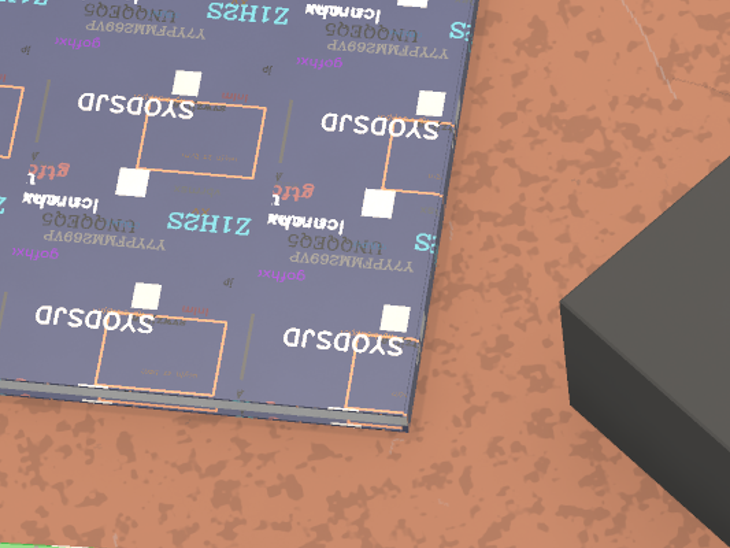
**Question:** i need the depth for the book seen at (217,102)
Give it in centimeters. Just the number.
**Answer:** 193

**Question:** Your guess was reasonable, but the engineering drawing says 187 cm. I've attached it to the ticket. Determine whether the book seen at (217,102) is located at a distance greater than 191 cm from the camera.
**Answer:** no

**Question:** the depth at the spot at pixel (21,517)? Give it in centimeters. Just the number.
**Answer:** 181

